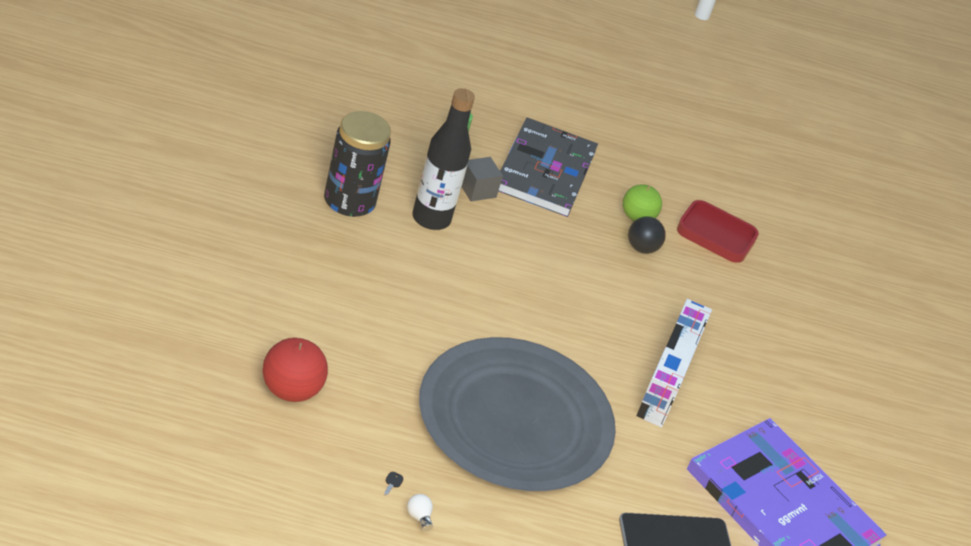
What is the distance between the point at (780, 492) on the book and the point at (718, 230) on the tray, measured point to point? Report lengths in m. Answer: 0.53 m
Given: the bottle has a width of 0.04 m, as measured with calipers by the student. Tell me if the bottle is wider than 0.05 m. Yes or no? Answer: no
